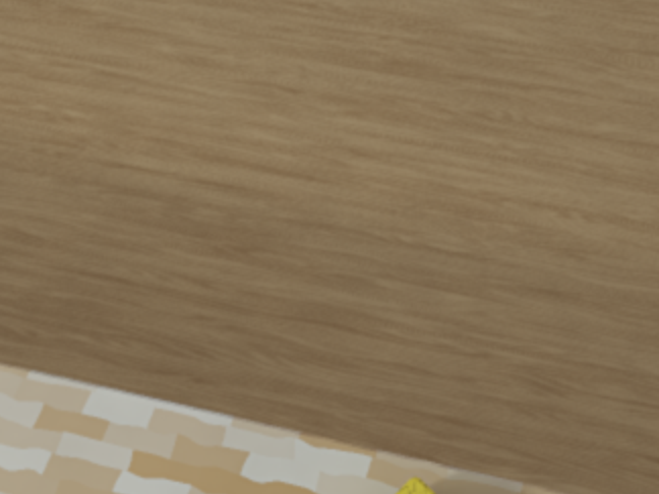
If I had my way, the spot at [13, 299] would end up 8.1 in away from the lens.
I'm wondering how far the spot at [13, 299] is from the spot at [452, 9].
33 in
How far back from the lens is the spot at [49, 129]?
54.6 in
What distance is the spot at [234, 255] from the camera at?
48.2 in
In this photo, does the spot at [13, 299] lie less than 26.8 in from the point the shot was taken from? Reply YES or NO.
NO
